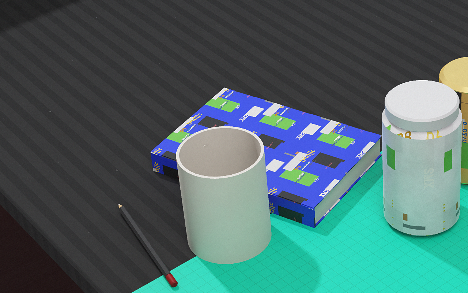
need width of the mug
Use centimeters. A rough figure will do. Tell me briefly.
In reality, the mug is 8 centimetres wide.
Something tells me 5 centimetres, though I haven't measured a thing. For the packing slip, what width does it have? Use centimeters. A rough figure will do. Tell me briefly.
Measured across, the mug comes to 8 centimetres.
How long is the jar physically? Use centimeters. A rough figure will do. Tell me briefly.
Along its longest axis, the jar measures 16 centimetres.
